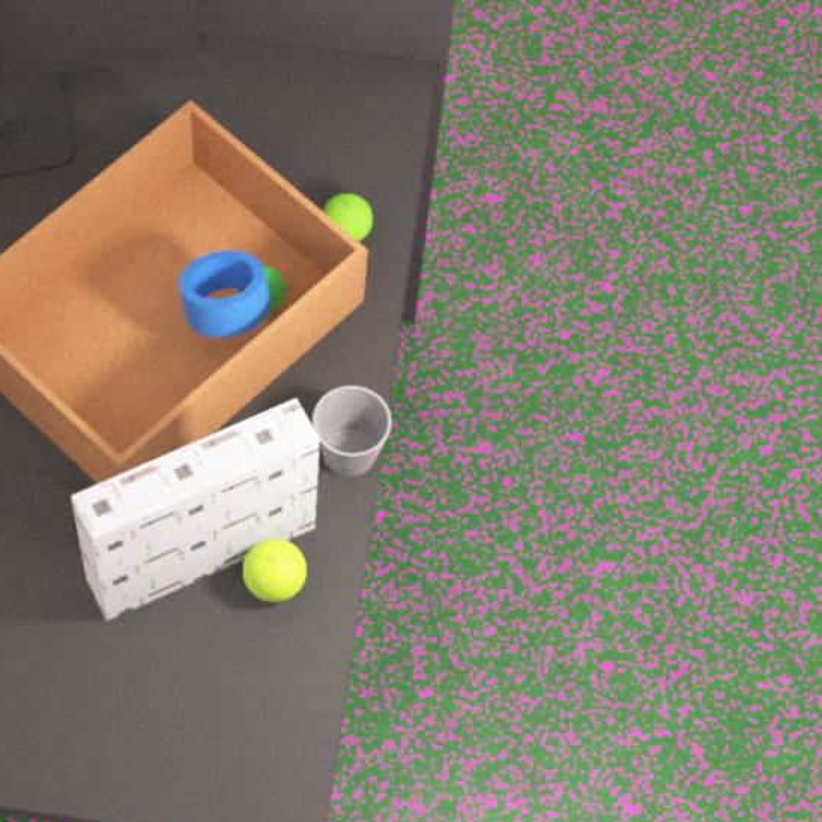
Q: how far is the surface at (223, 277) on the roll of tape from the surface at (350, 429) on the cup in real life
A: 0.24 metres.
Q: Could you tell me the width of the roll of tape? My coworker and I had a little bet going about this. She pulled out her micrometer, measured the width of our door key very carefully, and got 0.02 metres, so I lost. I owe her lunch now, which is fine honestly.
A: 0.1 metres.
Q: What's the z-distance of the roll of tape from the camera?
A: 2.64 metres.
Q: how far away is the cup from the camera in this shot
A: 2.62 metres.
